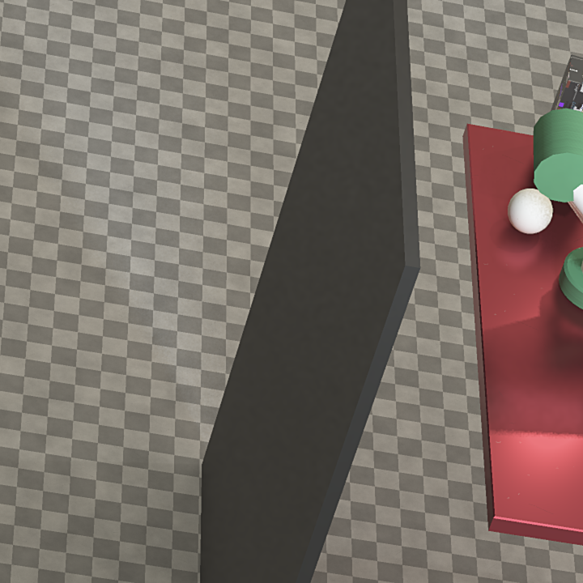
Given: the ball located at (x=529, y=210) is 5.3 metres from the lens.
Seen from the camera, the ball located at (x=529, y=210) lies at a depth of 5.3 metres.
